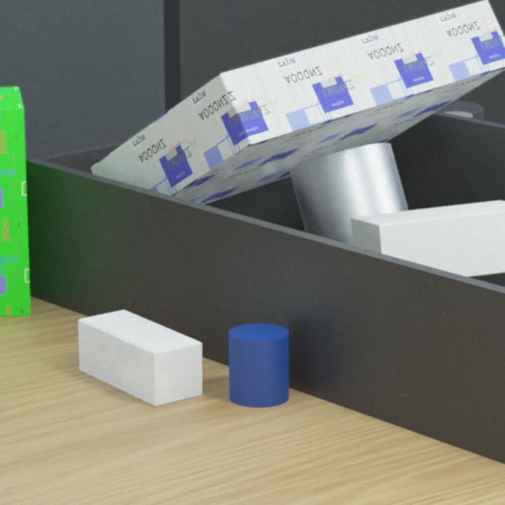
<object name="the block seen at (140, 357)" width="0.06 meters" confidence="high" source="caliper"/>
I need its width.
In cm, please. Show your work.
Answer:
True size ≈ 6.0 cm (as stated)
So the width is 6.0 cm.
